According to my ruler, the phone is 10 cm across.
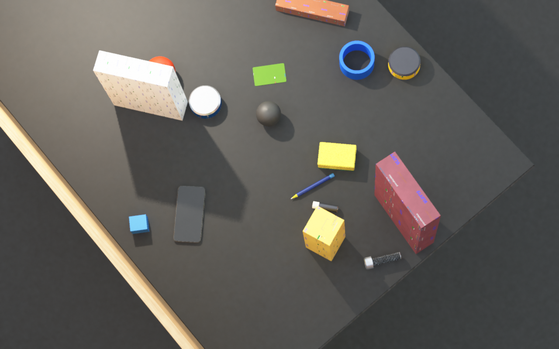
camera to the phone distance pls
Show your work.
Real span = 10.0 cm (as stated)
Edges: (175, 213), (203, 215)
Apparent span = sqrt((203 - 175)^2 + (215 - 213)^2) = 28 px
Focal length: about 1230 px
Distance from the camera = focal length * real span / apparent span = 1230 * 10.0 / 28 = 439.3 cm
